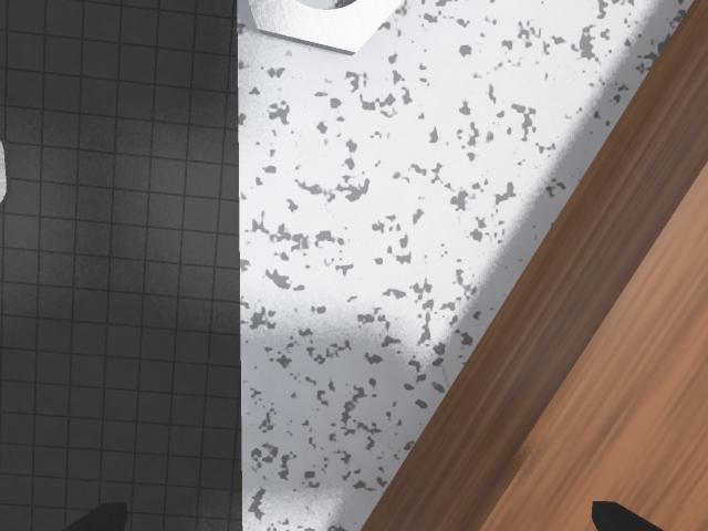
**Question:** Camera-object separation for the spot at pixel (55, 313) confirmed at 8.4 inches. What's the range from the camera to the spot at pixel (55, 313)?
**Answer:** 8.4 inches

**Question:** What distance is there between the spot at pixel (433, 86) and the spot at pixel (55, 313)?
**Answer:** 4.5 inches

